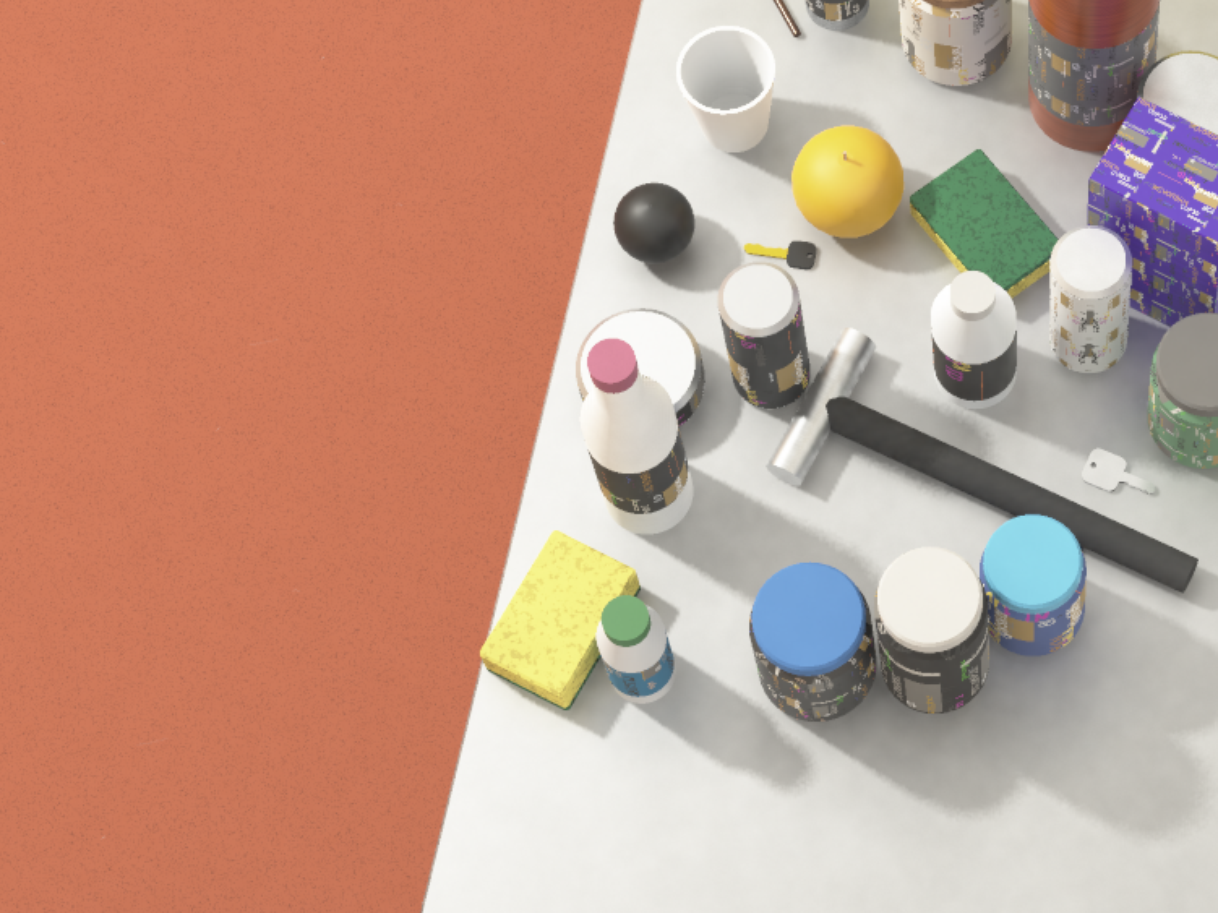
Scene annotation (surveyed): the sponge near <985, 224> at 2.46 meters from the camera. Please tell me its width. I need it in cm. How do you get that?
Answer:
Distance ≈ 246.0 cm (as stated)
Edge pixels: (950, 258), (1020, 198)
Apparent span = sqrt((1020 - 950)^2 + (258 - 198)^2) = 92 px
Focal length ≈ 3550 px
Real span = distance * apparent span / focal length = 246.0 * 92 / 3550 = 6.4 cm
